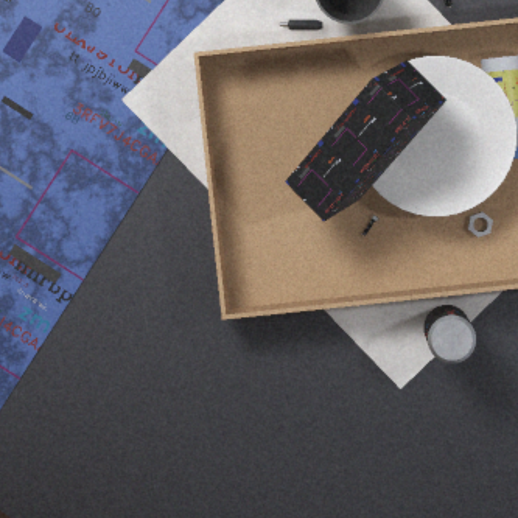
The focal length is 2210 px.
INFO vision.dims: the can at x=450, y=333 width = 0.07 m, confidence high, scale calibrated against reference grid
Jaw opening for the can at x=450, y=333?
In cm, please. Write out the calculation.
Physical size = 7.0 cm, as given
There's nothing to calculate: the width is 7.0 cm.
